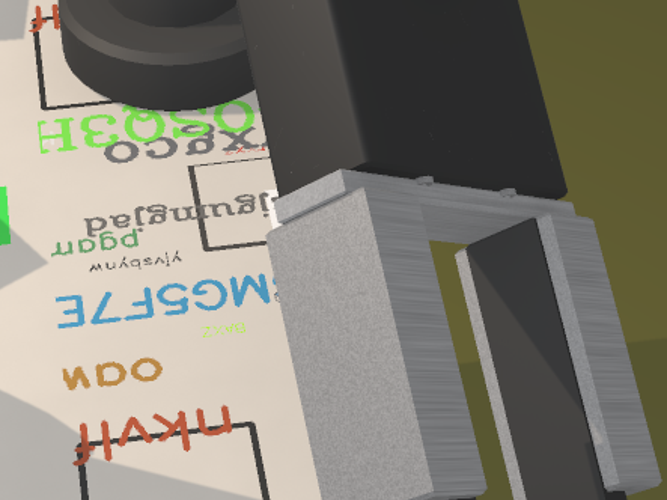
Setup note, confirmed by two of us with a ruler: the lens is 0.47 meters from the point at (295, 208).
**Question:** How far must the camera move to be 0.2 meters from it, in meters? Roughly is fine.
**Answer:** 0.27 meters.

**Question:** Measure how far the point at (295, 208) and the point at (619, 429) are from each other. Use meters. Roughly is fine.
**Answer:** About 0.1 meters.

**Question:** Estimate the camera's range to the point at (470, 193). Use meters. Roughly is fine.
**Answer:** About 0.5 meters.

